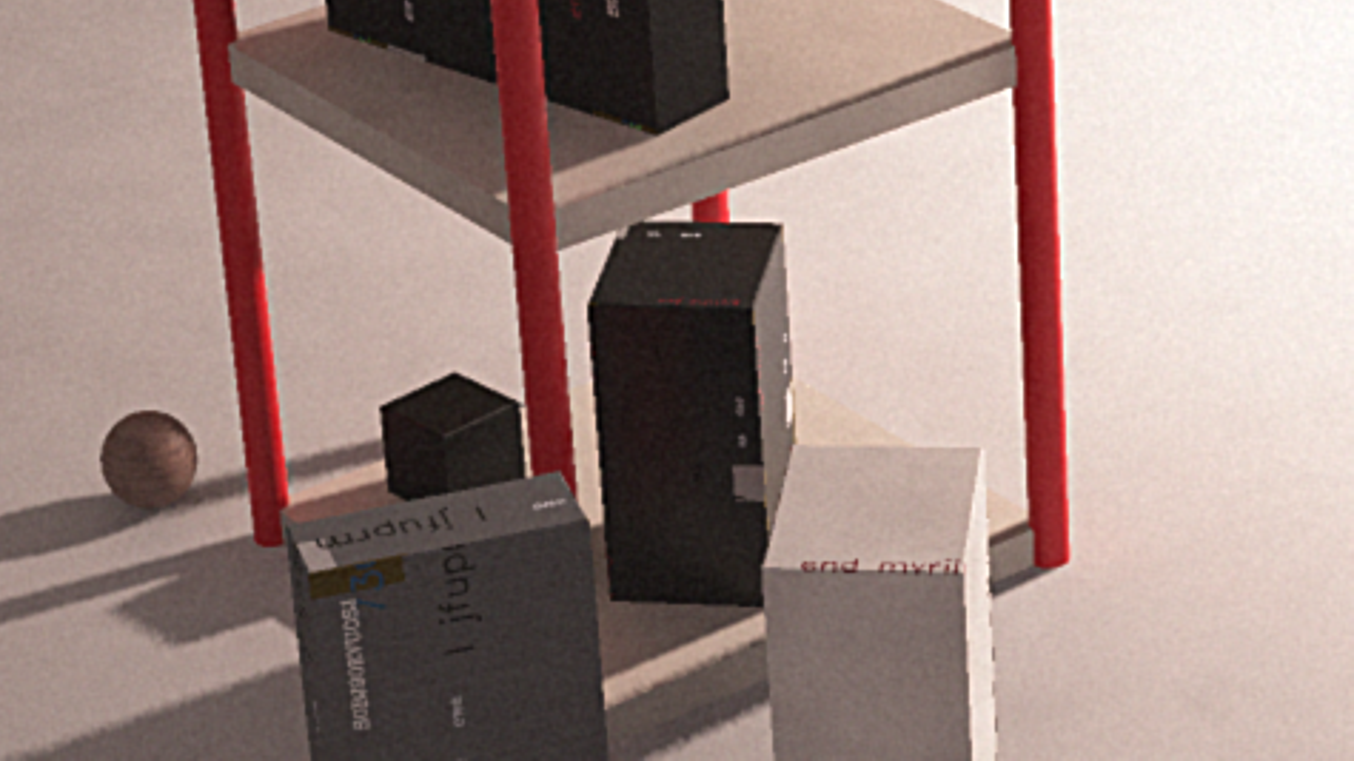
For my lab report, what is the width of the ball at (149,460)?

Roughly 4 centimeters

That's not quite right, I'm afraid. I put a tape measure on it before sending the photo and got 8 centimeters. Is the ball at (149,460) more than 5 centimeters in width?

Yes

